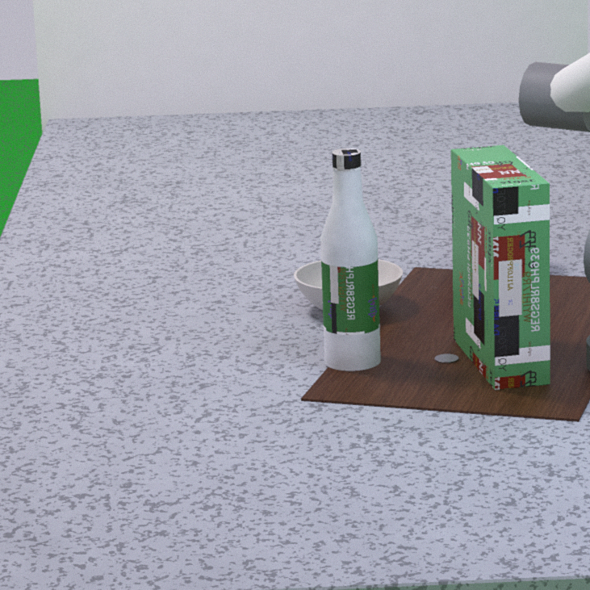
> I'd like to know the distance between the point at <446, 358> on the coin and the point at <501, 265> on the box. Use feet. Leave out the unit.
0.6
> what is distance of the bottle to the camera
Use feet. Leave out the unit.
7.5
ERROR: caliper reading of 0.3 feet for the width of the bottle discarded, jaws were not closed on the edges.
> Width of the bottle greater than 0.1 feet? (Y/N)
Y
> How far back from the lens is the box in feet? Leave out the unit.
7.2
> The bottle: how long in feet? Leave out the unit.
0.8
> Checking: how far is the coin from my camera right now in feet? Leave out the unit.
7.7
